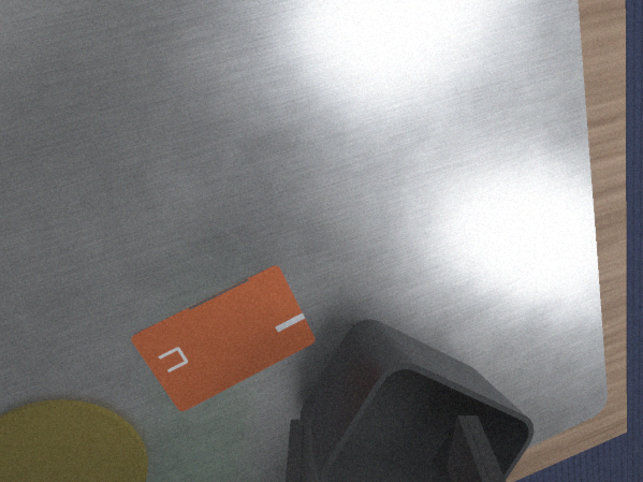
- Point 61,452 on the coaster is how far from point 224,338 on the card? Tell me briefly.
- Approximately 10.2 centimeters.
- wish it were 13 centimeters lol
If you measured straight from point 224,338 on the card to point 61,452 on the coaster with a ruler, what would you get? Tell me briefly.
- About 10.2 centimeters.
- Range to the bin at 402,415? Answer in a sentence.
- It's roughly 25.3 centimeters from the lens.
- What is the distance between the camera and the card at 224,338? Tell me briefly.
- Approximately 21.5 centimeters.
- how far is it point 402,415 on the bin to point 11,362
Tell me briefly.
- About 22.2 centimeters apart.
